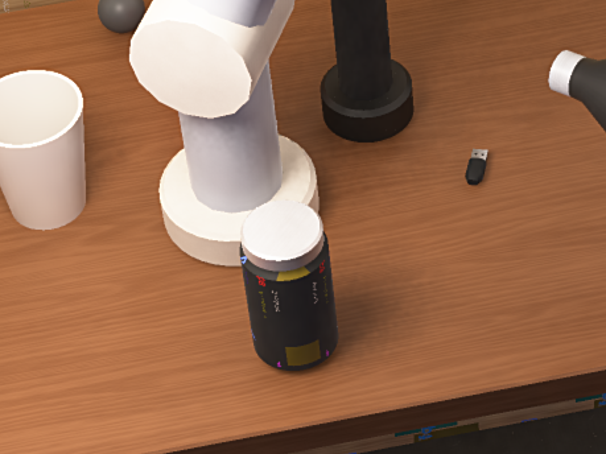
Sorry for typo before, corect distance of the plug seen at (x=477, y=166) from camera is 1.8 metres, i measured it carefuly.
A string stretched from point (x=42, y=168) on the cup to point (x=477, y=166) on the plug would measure 0.34 metres.
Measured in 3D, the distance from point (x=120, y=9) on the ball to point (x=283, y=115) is 0.17 metres.
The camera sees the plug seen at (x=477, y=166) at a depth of 1.8 metres.
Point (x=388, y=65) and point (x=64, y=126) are 0.26 metres apart.
